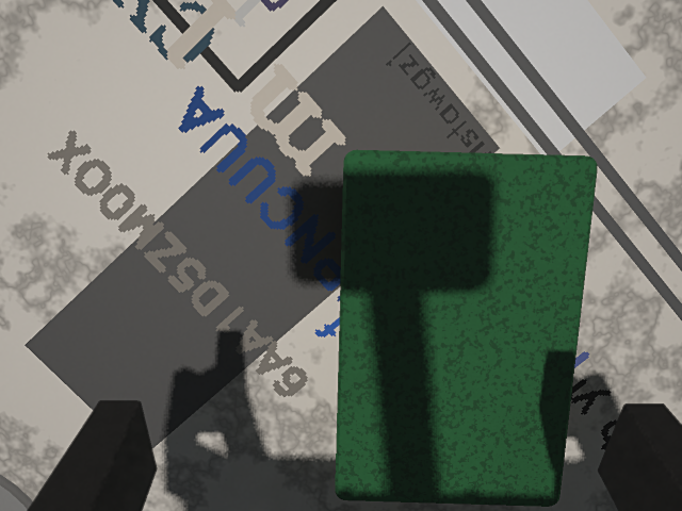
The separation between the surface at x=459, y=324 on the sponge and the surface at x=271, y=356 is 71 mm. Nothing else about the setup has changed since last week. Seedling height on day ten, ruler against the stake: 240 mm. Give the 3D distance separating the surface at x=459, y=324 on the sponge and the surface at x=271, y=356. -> 71 mm
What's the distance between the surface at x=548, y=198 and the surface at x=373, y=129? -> 60 mm
